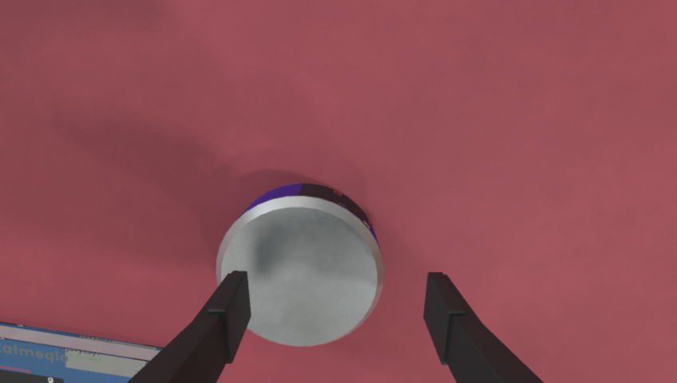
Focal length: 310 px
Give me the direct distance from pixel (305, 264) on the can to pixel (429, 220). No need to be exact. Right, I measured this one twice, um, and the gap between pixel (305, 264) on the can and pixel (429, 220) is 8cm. 8cm
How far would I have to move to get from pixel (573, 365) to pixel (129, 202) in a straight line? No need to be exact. 31cm
